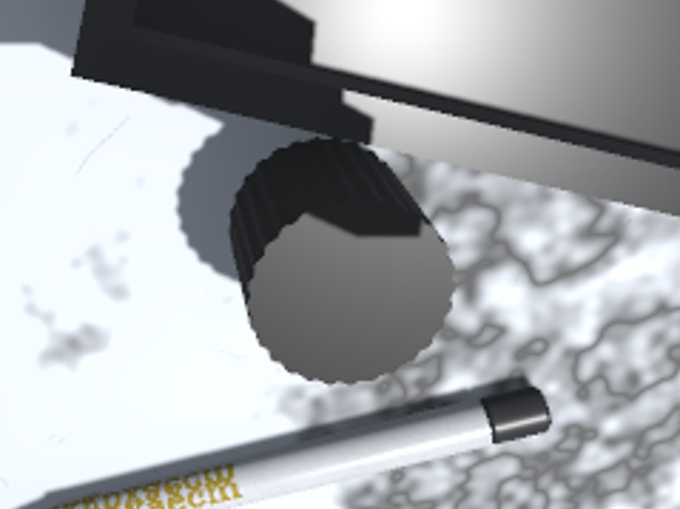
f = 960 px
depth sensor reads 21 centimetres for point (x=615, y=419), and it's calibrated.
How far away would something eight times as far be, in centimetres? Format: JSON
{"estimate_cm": 168}
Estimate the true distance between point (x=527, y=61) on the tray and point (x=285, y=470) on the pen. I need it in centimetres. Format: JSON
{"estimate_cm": 8.7}
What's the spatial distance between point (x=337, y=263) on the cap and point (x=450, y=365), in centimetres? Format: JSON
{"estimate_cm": 5.7}
